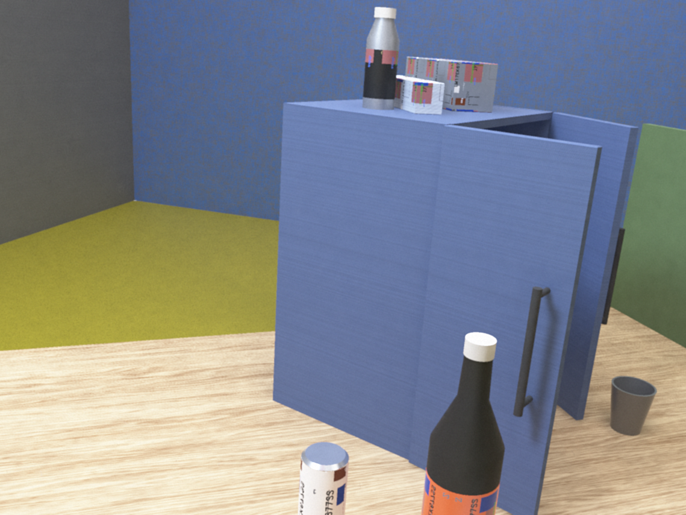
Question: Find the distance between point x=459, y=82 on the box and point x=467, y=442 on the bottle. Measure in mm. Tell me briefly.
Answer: roughly 572 mm

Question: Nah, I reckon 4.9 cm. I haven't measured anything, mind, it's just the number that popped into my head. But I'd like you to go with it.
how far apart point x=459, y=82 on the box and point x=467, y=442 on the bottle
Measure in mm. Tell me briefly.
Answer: Around 572 mm.

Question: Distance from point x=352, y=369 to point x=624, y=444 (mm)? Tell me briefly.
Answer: ~447 mm

